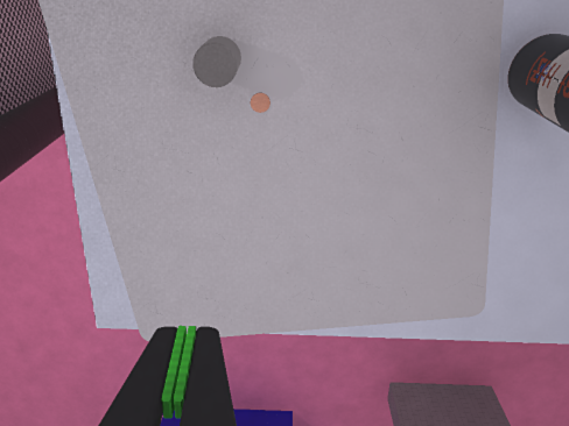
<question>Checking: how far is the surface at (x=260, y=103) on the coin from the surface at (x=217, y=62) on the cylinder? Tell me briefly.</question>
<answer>They're about 2.7 inches apart.</answer>
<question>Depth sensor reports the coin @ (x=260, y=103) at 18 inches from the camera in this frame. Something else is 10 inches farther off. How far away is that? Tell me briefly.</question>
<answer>That would be 28 inches.</answer>
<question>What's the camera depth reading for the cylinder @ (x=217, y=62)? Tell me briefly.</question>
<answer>15.8 inches.</answer>
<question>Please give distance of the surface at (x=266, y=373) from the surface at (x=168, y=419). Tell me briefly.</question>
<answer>I get 14.6 inches.</answer>
